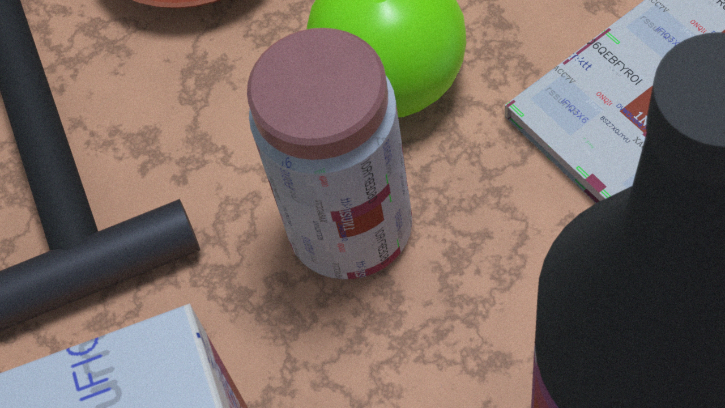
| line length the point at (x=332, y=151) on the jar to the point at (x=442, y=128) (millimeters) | 150 |
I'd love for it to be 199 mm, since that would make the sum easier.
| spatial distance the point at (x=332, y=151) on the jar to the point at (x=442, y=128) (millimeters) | 150 |
